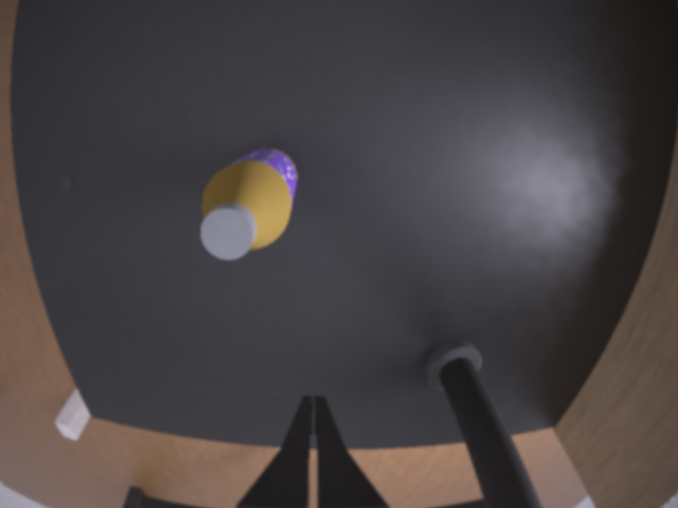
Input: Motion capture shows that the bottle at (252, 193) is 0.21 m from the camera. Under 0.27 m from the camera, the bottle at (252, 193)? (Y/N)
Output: Y
